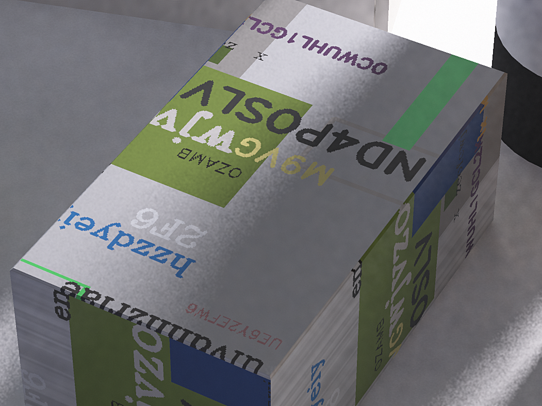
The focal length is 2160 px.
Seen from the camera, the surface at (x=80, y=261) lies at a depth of 0.64 m.
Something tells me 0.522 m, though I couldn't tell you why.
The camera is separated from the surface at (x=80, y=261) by 0.64 m.
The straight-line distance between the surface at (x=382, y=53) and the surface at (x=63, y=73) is 0.151 m.
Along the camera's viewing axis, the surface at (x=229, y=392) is 0.619 m out.
